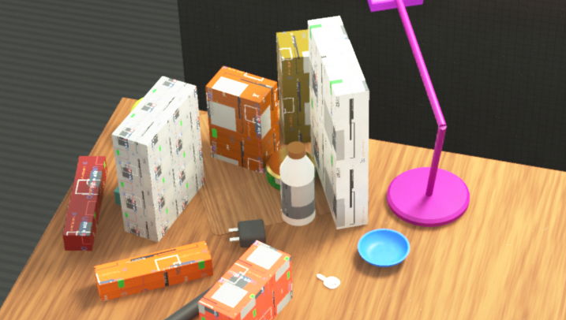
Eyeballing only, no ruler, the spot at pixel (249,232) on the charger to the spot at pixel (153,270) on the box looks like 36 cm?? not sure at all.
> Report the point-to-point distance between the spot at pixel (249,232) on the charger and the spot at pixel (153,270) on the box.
about 18 cm
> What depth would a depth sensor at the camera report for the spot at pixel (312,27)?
about 255 cm
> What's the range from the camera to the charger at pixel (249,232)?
about 258 cm
